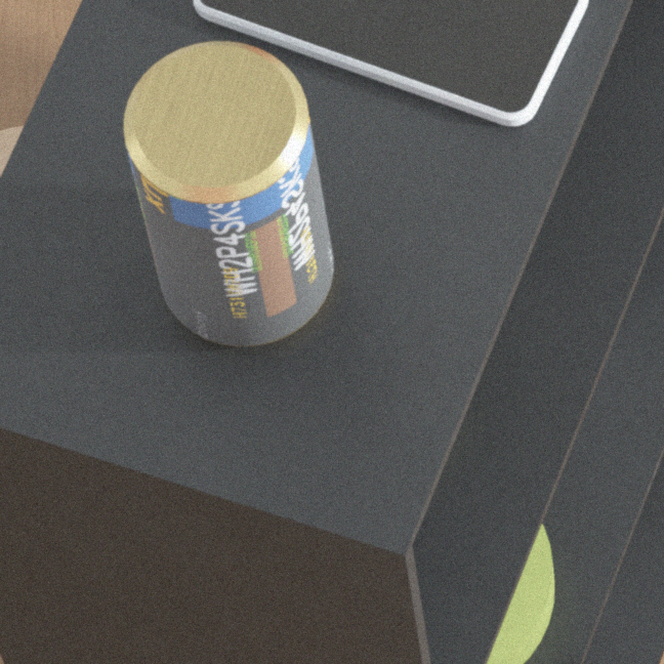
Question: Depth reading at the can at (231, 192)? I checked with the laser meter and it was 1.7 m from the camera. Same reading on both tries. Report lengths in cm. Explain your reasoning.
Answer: Depth = 170.0 cm (given)
So the depth is 170.0 cm.
